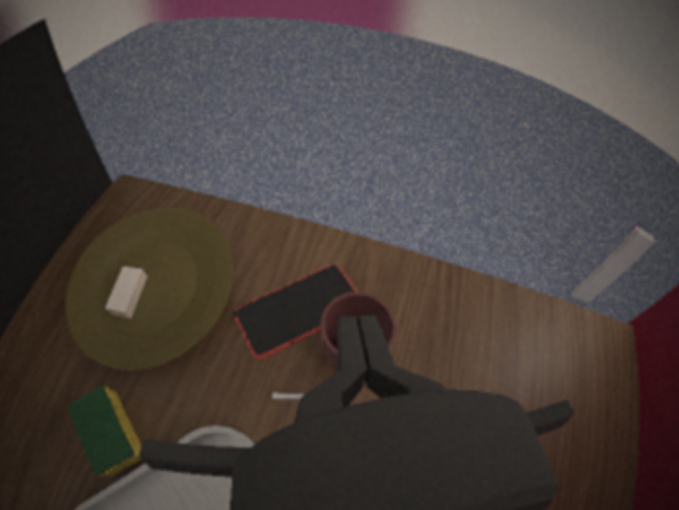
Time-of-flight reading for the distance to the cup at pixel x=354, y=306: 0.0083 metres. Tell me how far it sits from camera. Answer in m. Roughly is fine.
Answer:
That 0.0083 metres doesn't fit this picture. I'd estimate 0.33 metres.
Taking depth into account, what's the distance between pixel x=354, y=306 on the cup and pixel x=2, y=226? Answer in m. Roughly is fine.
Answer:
Approx. 0.54 metres
